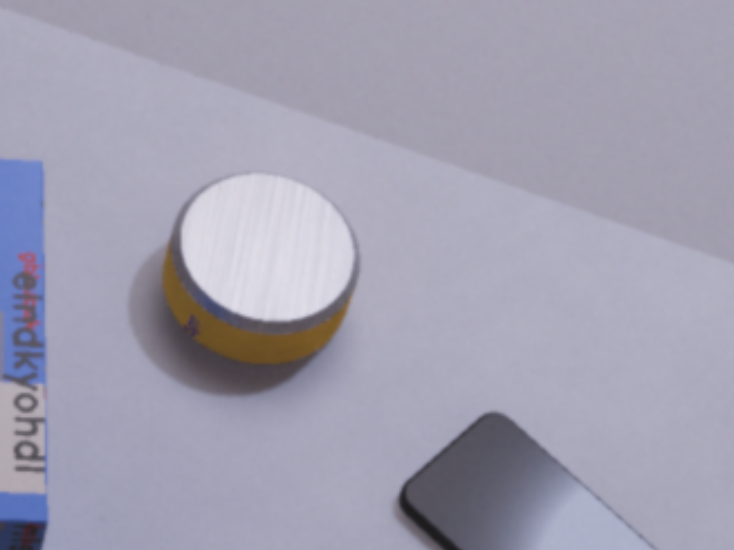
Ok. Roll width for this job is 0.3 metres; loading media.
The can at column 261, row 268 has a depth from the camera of 1.4 metres.
